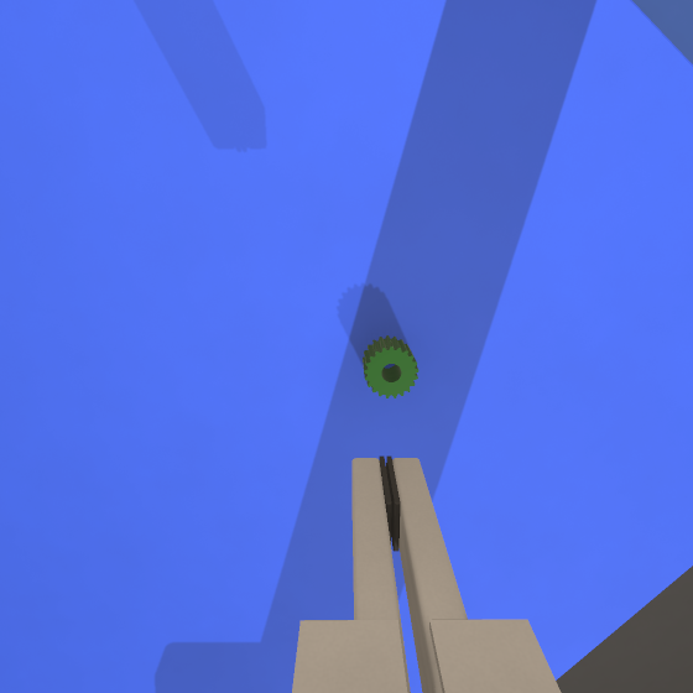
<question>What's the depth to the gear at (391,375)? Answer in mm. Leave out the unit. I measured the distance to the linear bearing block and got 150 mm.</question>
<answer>239</answer>
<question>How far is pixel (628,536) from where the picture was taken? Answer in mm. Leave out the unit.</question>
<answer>282</answer>
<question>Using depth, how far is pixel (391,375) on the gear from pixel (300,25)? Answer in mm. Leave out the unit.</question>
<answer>174</answer>
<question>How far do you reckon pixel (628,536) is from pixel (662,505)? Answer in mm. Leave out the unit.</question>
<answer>29</answer>
